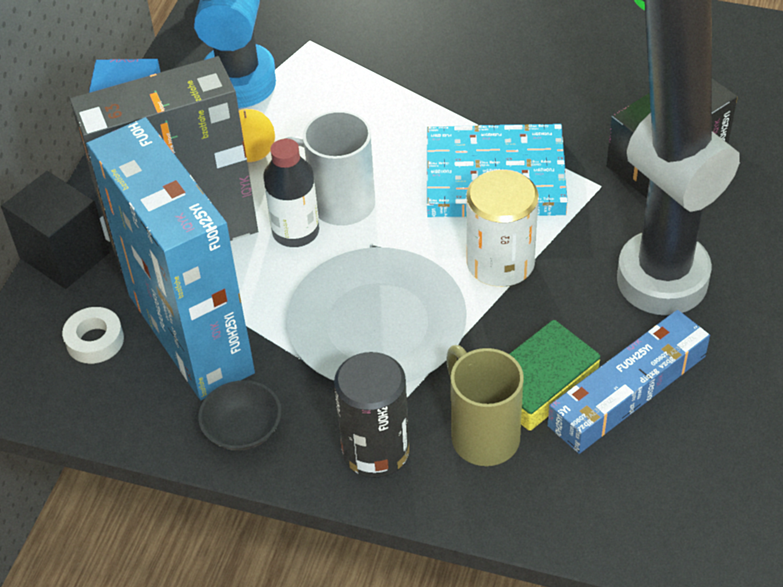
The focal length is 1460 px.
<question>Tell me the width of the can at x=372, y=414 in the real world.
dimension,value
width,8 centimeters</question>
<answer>8 centimeters.</answer>
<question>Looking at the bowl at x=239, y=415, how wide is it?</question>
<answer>10 centimeters.</answer>
